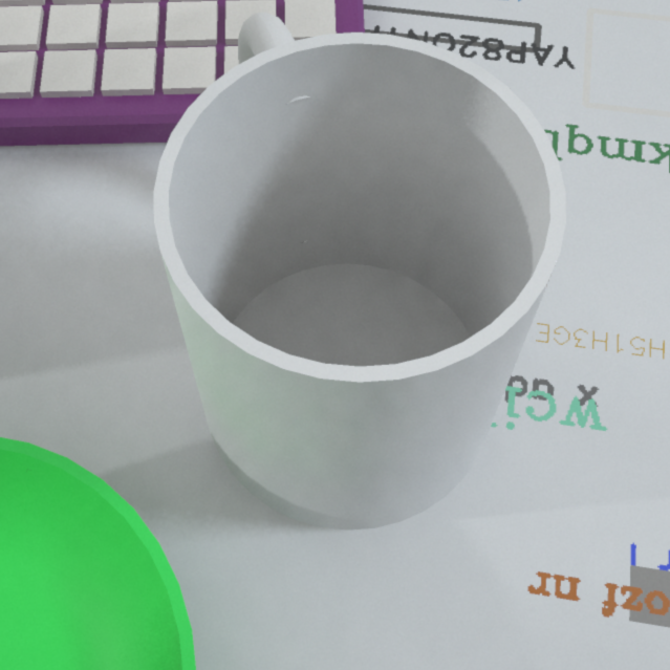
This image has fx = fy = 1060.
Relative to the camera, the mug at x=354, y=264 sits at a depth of 311 mm.
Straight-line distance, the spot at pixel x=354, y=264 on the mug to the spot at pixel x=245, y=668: 116 mm.
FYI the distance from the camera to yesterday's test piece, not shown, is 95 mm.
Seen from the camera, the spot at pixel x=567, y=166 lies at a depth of 331 mm.
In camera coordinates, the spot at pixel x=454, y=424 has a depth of 227 mm.
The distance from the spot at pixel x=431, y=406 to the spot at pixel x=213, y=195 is 74 mm.
